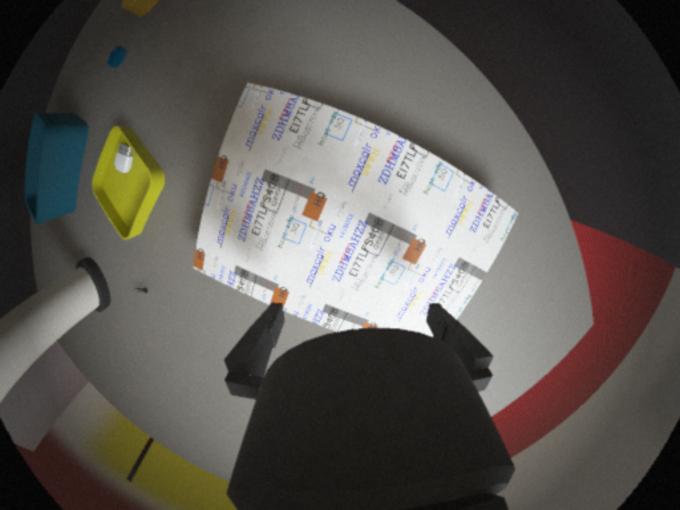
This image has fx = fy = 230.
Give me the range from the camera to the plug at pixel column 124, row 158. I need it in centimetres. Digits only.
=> 15.6
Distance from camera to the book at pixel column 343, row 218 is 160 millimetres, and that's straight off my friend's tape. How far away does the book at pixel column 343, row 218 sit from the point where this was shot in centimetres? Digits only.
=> 16
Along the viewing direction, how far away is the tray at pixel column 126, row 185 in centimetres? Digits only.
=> 18.1
